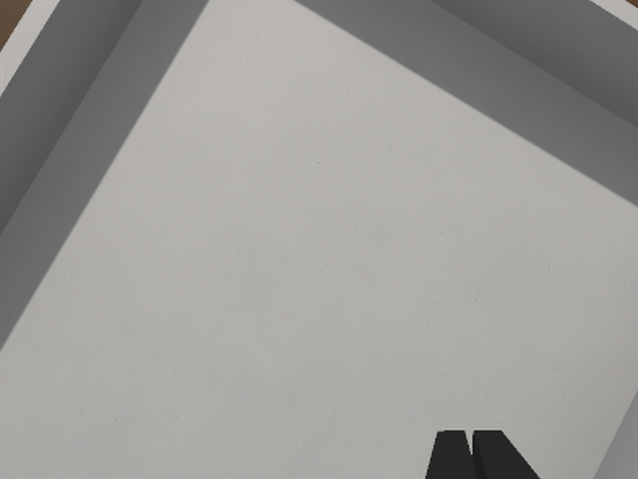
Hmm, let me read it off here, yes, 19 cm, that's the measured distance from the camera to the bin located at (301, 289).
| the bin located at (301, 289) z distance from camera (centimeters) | 19 |
